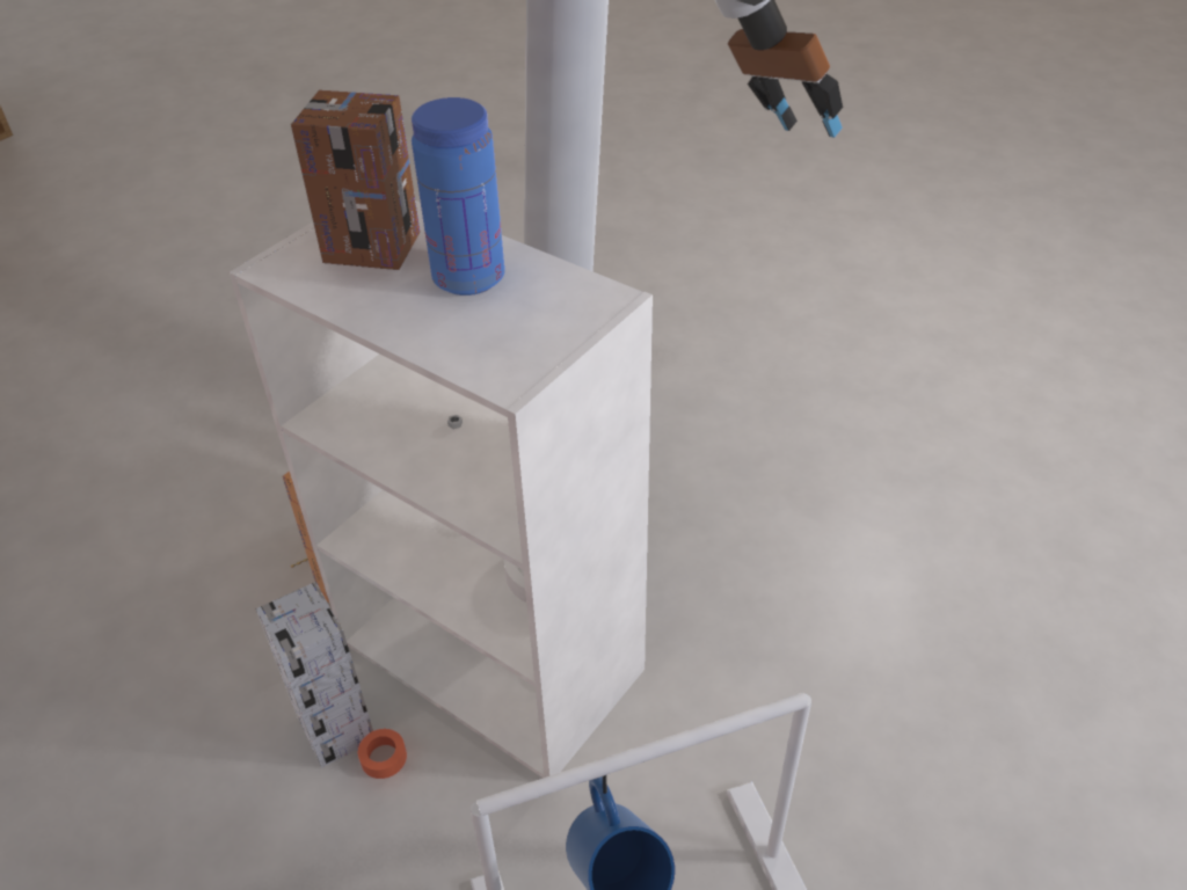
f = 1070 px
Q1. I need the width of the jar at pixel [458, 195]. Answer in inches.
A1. 2.4 inches

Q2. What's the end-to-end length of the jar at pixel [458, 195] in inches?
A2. 6.2 inches

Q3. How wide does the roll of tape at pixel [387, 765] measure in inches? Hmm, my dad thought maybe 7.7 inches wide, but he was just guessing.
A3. 2.1 inches

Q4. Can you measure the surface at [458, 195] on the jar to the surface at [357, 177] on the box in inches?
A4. 4 inches

